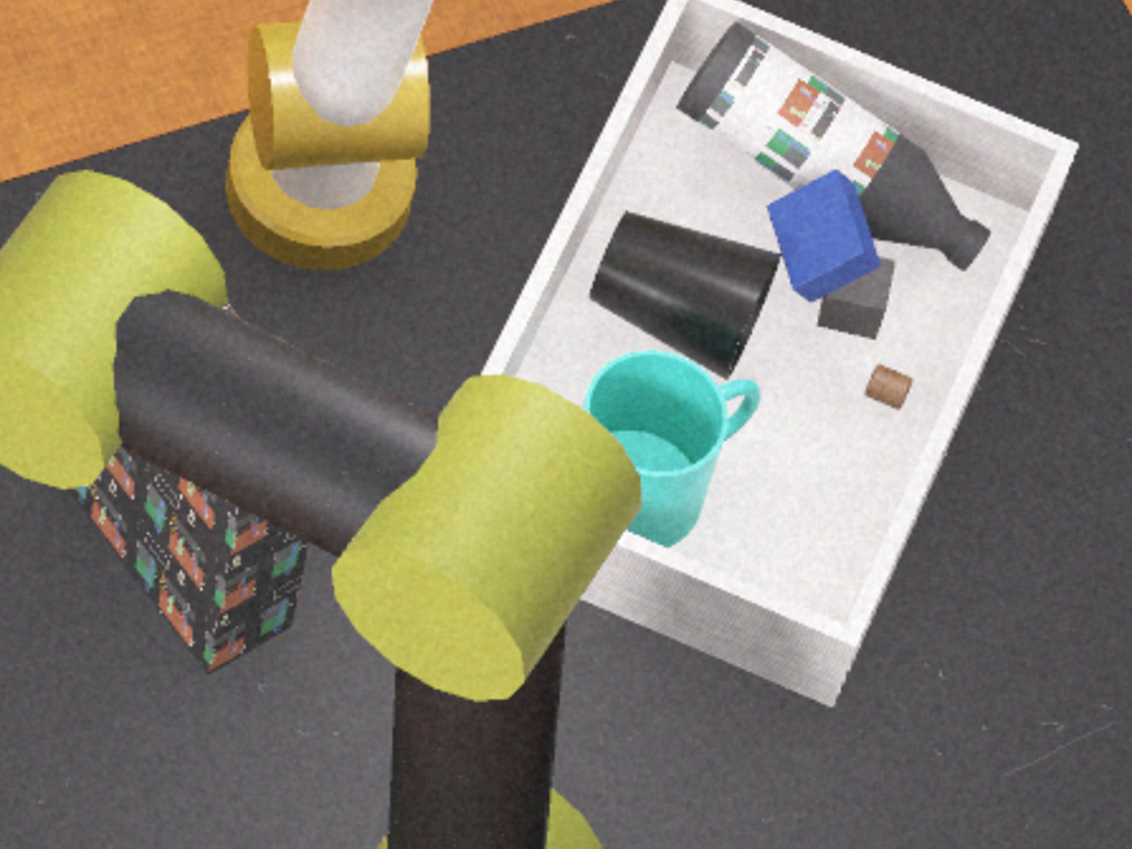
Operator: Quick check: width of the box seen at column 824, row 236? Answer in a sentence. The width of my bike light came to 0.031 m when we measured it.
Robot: That'd be about 0.05 m.
